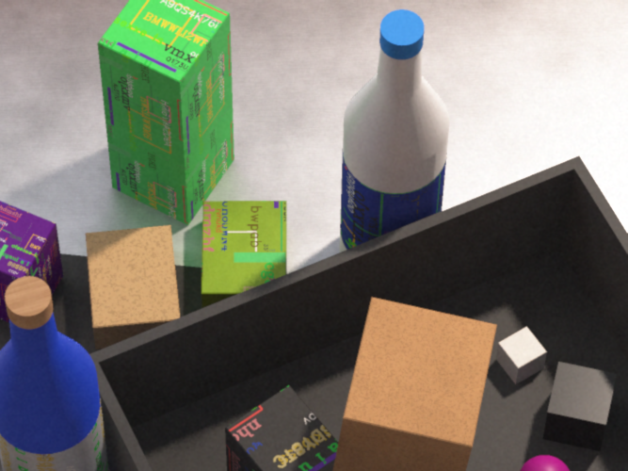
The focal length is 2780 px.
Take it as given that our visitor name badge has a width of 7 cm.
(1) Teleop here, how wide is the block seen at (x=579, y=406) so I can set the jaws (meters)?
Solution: Approximately 0.04 metres
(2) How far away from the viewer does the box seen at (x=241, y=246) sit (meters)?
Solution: Approximately 2.13 metres
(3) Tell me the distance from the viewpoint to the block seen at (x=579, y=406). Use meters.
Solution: Approximately 2.04 metres
